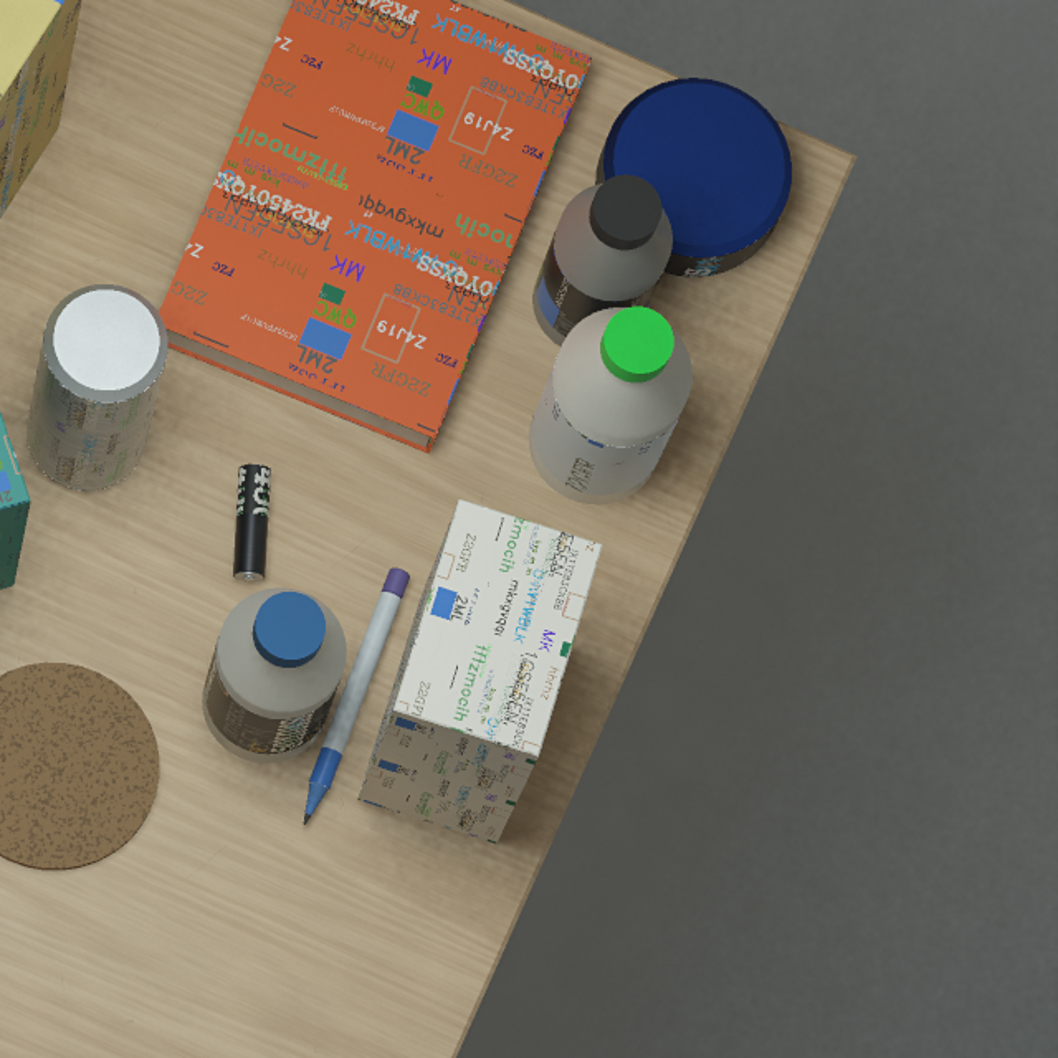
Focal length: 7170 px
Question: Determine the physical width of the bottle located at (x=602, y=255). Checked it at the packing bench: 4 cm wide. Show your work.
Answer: Real size = 4.0 cm, as given
Answer: 4.0 cm
